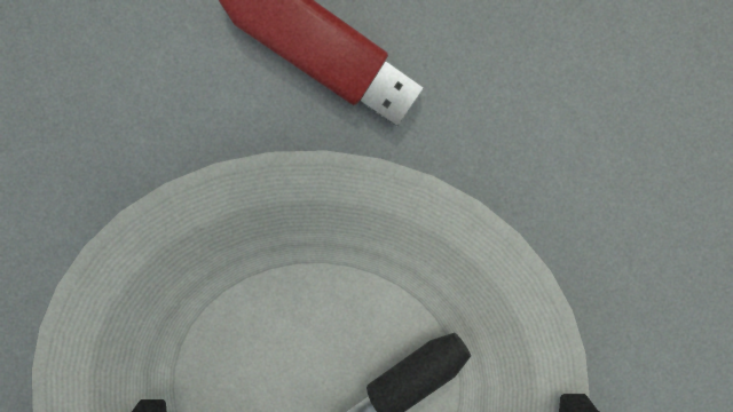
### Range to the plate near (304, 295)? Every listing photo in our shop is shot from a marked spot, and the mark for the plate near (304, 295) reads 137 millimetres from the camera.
137 millimetres.

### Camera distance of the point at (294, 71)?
125 millimetres.

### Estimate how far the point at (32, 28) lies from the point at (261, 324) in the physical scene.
99 millimetres.

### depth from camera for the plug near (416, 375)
129 millimetres.

